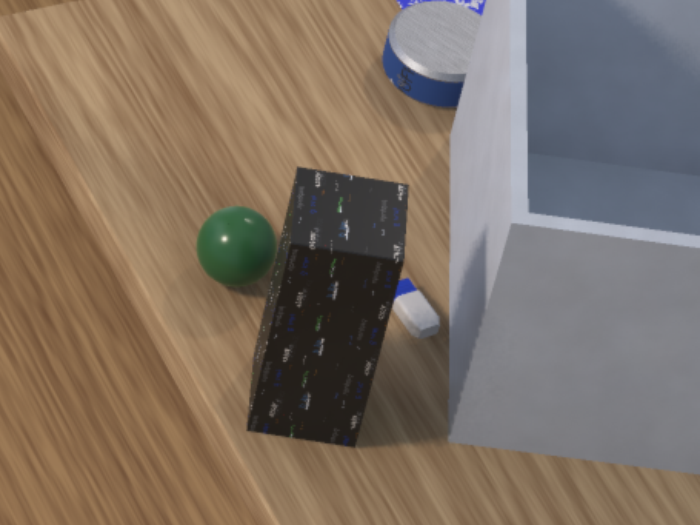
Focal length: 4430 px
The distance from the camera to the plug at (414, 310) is 3.1 metres.
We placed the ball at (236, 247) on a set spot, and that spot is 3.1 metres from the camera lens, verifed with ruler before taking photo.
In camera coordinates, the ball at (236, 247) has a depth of 3.1 metres.
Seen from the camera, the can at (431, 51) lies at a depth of 3.3 metres.
